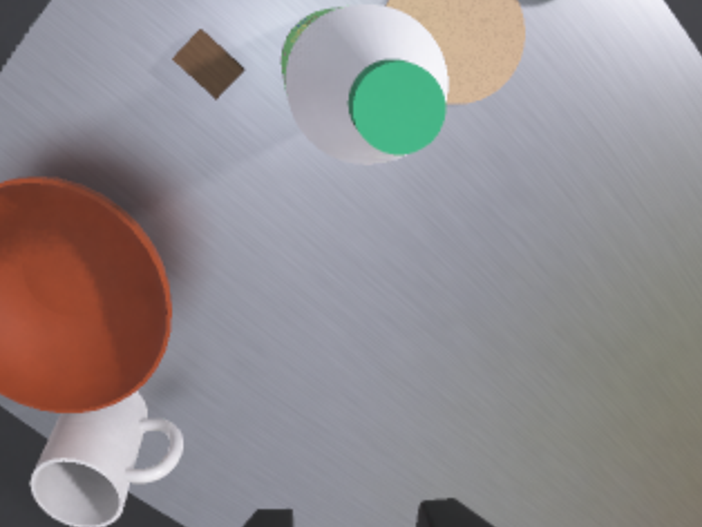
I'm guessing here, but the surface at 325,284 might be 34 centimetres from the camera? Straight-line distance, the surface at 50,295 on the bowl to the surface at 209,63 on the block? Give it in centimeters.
About 20.8 centimetres
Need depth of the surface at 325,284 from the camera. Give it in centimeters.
About 45.4 centimetres
